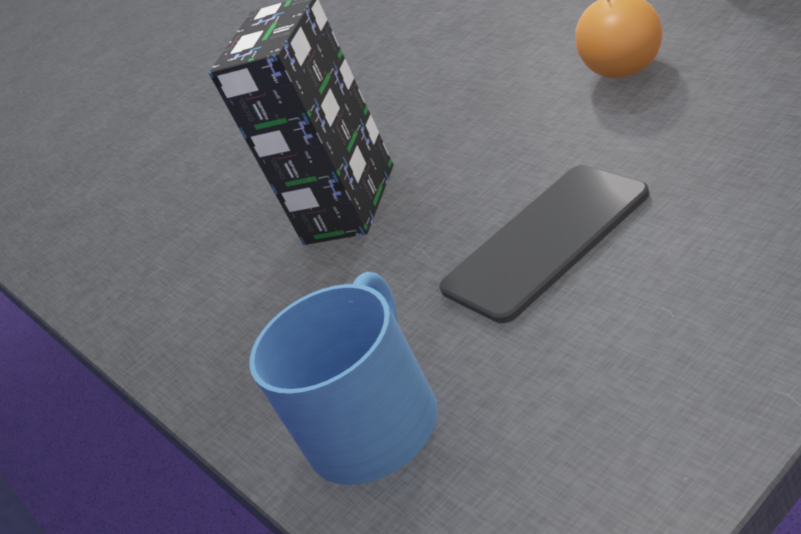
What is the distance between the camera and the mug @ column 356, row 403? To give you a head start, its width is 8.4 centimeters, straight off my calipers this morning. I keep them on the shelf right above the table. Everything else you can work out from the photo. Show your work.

Actual size ≈ 8.4 cm (from the question)
Endpoints: (277, 414), (414, 357)
Size in the image = √((414 − 277)² + (414 − 357)²) = 148 px
Focal length ≈ 990 px
Depth = focal length × actual size ÷ size in the image = 990 × 8.4 ÷ 148 = 56.2 cm
